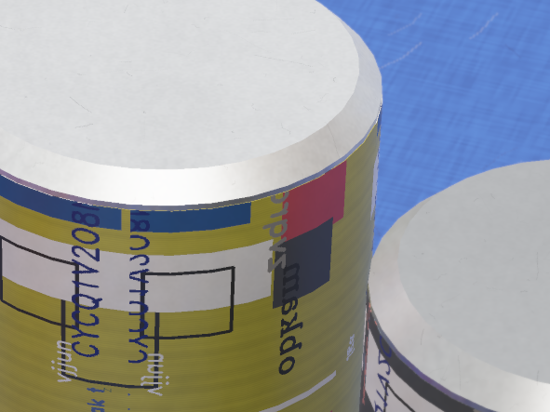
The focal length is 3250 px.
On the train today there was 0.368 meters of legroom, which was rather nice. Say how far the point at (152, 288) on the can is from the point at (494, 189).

0.062 meters.

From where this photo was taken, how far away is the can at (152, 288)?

0.513 meters.

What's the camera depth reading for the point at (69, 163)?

0.507 meters.

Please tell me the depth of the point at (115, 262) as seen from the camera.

0.511 meters.

